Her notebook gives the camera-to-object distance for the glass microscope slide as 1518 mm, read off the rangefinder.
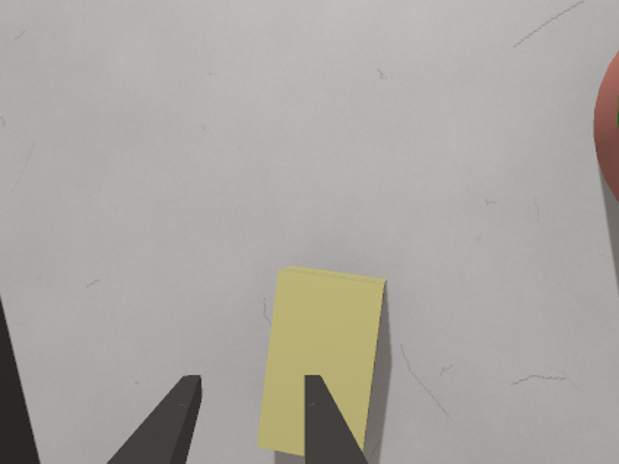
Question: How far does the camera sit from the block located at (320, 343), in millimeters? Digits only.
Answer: 122

